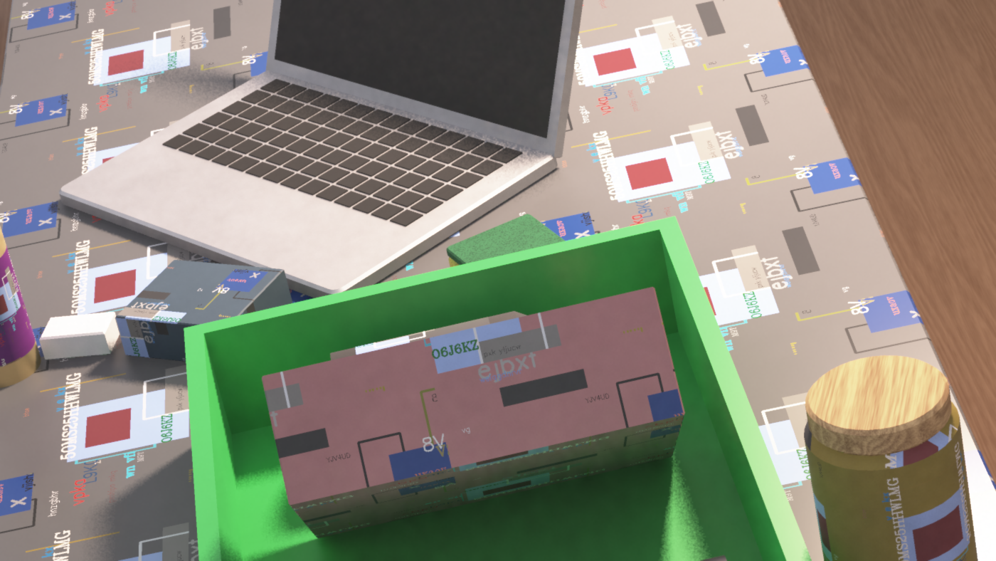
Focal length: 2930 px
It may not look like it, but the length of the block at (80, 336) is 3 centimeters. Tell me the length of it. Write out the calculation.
Actual span ≈ 3.0 cm, as given
No estimate is needed, so the answer is 3.0 cm.
